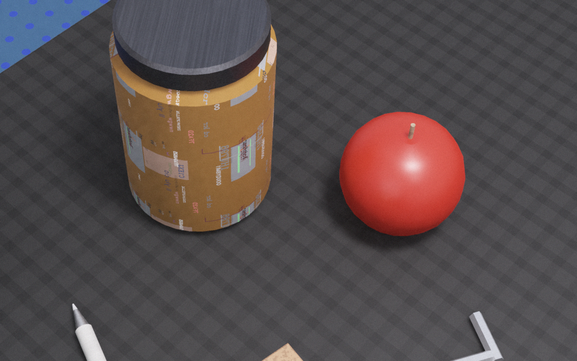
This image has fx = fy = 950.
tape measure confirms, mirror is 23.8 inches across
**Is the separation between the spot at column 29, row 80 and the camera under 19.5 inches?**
no

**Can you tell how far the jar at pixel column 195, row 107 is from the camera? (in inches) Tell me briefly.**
Measured from the camera, the jar at pixel column 195, row 107 is 17.6 inches away.

